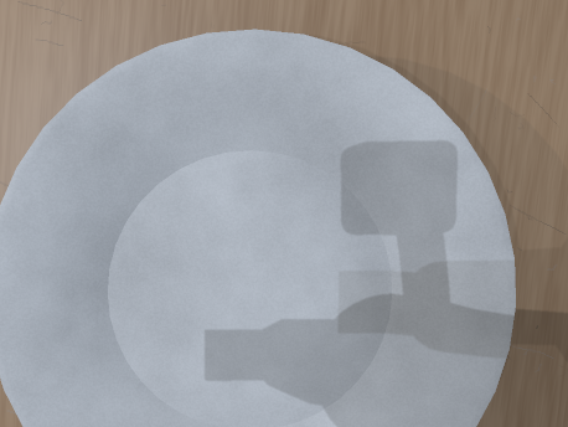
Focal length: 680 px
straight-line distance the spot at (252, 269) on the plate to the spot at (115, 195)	58 millimetres.
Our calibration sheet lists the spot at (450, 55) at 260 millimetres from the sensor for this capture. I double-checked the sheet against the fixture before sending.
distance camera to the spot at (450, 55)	260 millimetres.
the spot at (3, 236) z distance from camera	234 millimetres.
